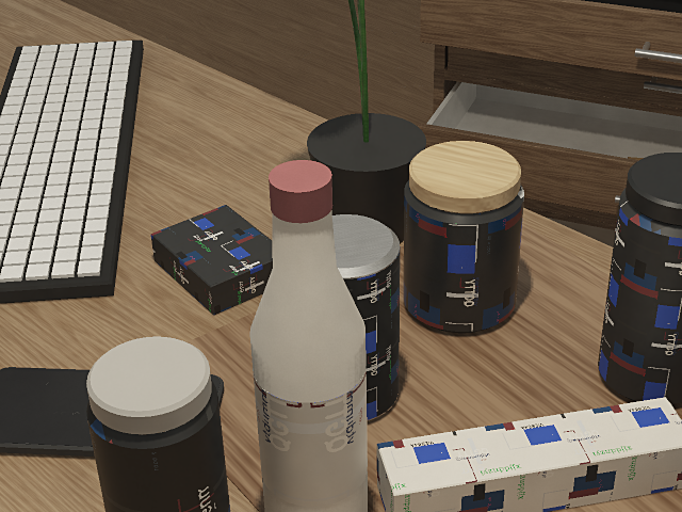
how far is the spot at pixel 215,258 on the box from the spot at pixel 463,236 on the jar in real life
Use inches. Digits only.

7.7

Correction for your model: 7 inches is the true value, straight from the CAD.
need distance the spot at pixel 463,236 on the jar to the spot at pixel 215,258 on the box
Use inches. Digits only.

7

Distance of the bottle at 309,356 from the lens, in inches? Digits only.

20.8

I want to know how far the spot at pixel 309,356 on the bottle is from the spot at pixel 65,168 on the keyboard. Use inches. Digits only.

17.4

